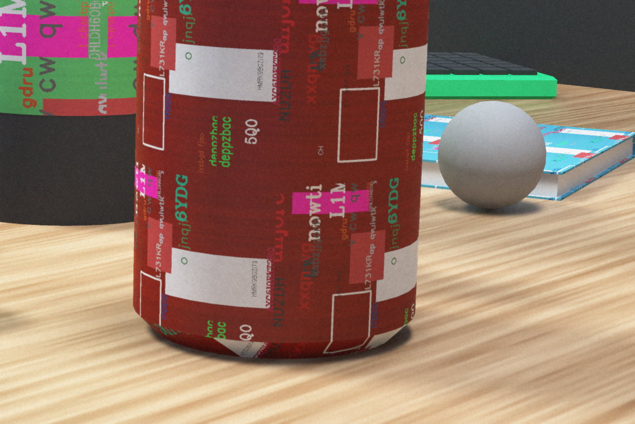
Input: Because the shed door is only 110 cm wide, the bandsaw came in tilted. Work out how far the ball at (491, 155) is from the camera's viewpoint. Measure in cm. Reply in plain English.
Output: 67 cm, roughly.
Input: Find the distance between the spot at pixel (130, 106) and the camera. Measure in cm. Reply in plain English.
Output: I'd estimate 63 cm.
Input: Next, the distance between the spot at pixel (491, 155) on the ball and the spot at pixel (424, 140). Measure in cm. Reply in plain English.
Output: Roughly 12 cm in a straight line.
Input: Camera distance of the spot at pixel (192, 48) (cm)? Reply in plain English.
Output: Depth: 45 cm.
